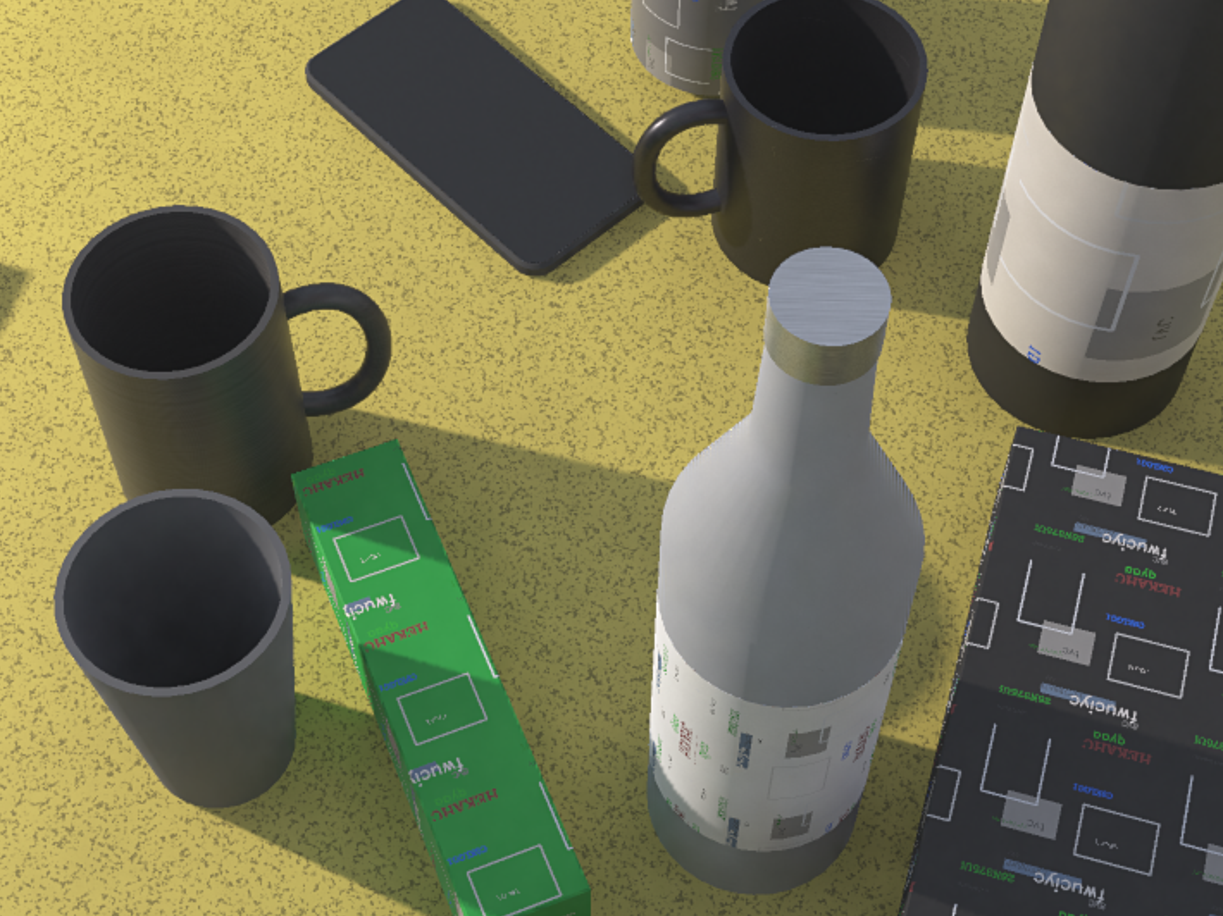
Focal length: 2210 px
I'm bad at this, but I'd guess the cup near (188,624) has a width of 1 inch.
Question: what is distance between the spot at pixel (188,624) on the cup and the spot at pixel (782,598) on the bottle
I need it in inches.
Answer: roughly 10.4 inches

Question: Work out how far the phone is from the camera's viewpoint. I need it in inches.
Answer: roughly 37.4 inches

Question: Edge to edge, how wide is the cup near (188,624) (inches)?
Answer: roughly 2.9 inches

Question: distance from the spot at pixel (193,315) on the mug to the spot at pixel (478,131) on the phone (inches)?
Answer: roughly 6.7 inches

